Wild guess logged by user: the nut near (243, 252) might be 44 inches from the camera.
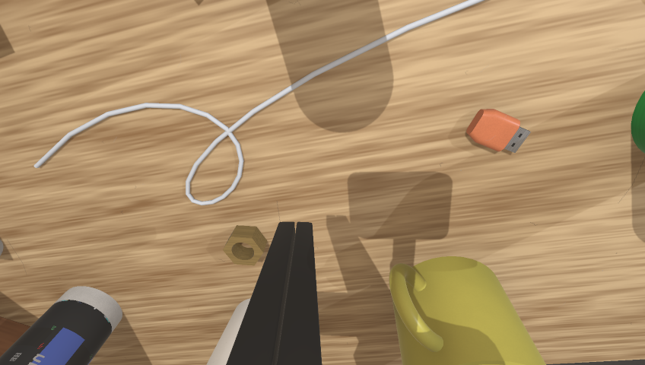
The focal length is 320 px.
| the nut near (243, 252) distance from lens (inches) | 9.4 |
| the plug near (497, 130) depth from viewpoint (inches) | 7 |
